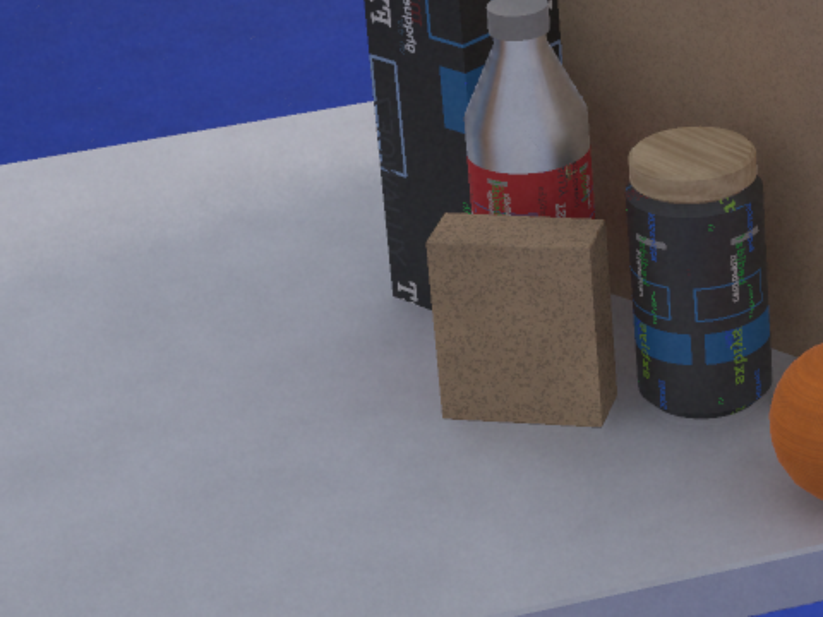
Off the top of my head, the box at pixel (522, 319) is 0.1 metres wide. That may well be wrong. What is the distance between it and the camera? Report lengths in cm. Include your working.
Real span ~ 8.6 cm
Edges: (434, 326), (611, 314)
Apparent span = sqrt((611 - 434)**2 + (326 - 314)**2) = 177 px
Focal length ~ 3370 px
Distance = focal length * real span / apparent span = 3370 * 8.6 / 177 = 163.7 cm
